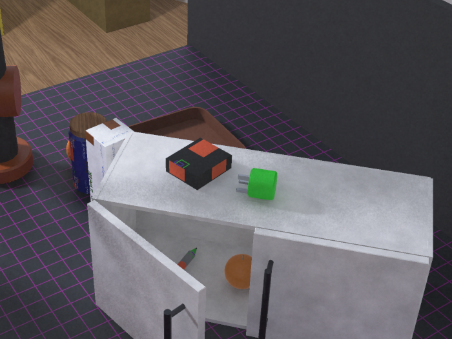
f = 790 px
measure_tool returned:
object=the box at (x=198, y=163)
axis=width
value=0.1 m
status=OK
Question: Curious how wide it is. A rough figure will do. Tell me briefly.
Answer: 0.1 m wide.

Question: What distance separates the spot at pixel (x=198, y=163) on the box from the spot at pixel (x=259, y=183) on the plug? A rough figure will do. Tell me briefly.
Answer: Straight line: 0.12 m.

